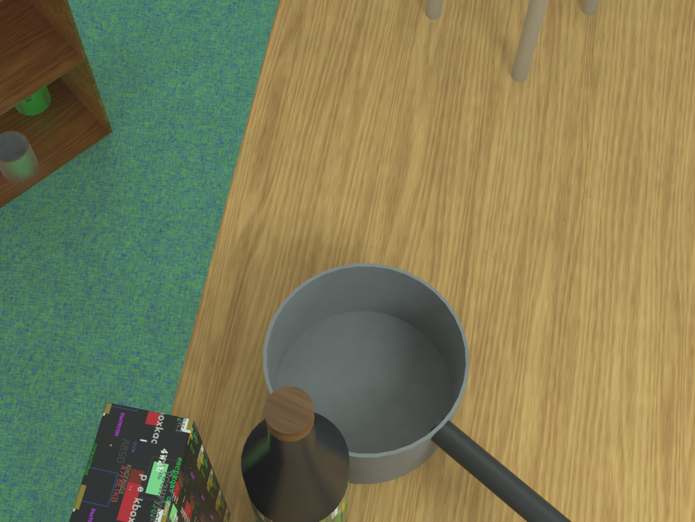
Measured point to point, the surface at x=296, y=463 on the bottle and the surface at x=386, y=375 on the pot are 28.5 cm apart.
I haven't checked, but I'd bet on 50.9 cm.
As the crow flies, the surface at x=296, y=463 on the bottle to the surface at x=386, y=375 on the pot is 28.5 cm.
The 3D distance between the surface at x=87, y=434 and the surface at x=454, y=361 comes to 112.1 cm.
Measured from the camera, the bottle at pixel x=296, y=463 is 69.3 cm away.
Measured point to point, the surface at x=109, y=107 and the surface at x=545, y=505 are 159.4 cm apart.
